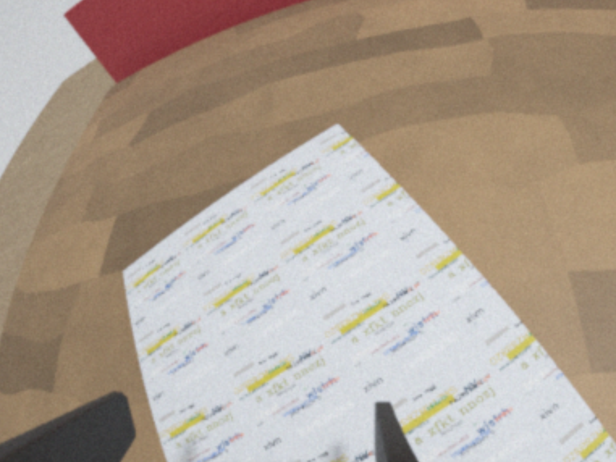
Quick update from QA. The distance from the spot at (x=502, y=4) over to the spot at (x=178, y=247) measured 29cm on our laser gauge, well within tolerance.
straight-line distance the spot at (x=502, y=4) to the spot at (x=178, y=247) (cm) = 29
